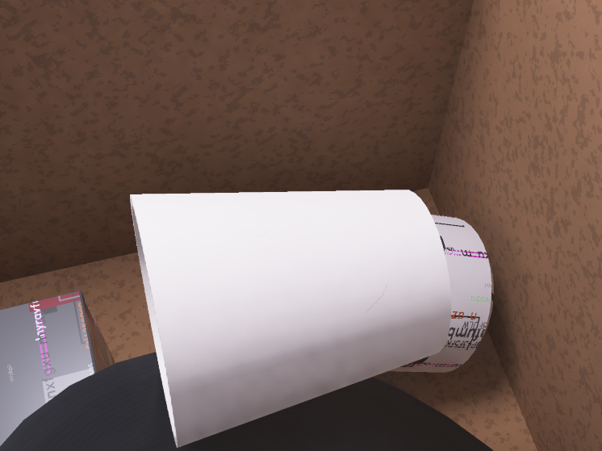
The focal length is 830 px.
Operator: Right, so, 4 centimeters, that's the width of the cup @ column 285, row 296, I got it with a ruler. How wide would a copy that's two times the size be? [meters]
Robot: It works out to 0.08 m.
